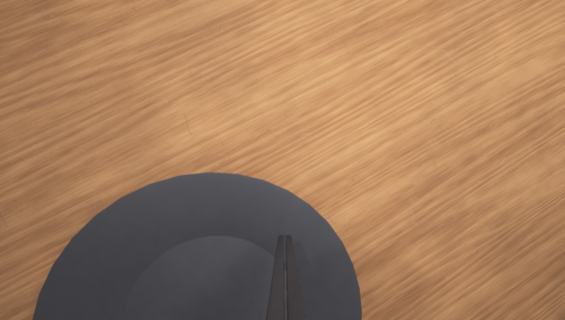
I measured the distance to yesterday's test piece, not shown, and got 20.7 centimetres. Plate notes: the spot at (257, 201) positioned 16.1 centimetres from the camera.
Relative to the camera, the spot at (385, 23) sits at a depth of 18.7 centimetres.
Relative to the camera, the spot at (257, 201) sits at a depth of 16.1 centimetres.
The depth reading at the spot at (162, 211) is 15.3 centimetres.
